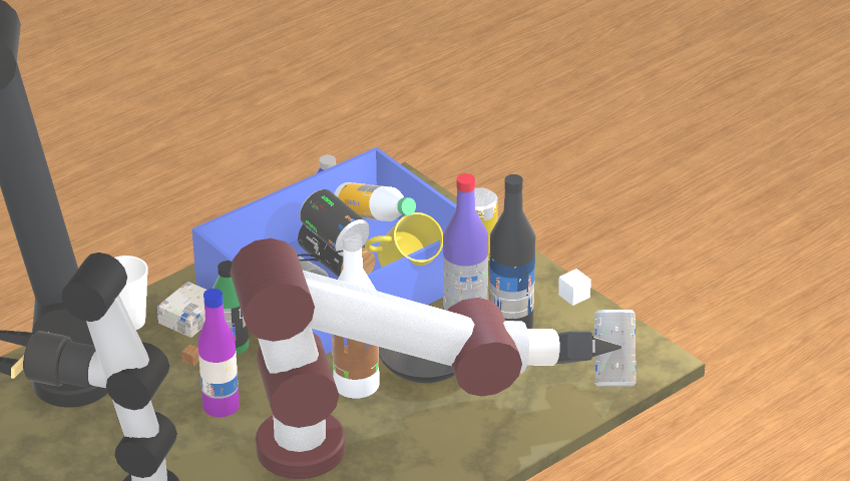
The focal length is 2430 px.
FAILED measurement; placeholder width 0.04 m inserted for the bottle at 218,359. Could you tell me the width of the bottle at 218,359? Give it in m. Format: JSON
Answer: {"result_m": 0.06}
